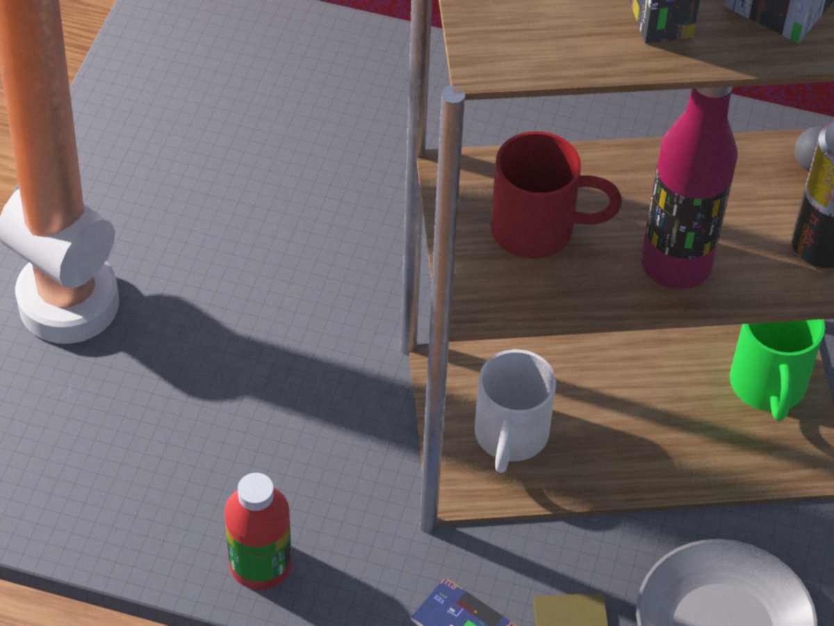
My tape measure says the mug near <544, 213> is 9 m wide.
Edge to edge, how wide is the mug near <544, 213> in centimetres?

9 m can't be right. It looks like about 9 centimeters.

